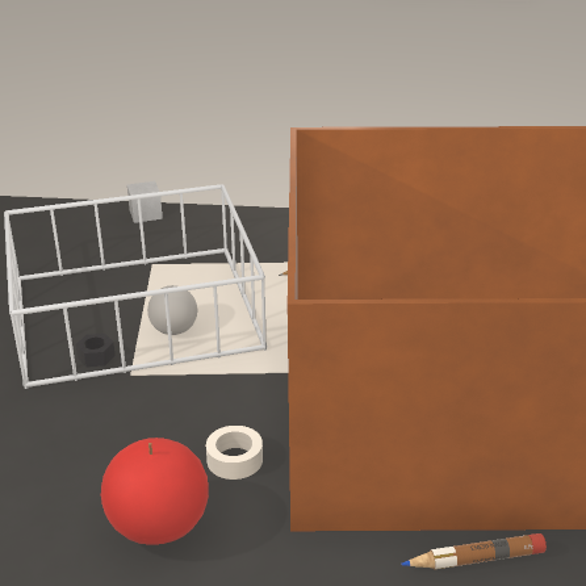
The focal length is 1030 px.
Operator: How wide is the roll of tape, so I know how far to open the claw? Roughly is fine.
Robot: 5 cm
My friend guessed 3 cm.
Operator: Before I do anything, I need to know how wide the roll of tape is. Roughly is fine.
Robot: 5 cm
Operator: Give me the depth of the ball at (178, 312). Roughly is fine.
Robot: 103 cm
